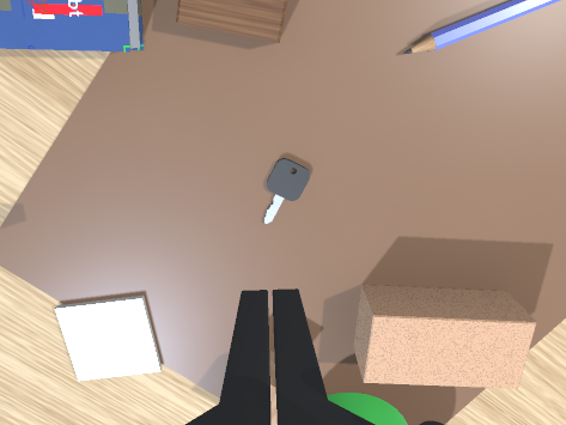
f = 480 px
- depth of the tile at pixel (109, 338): 326mm
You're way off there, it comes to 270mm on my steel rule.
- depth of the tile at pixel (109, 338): 270mm
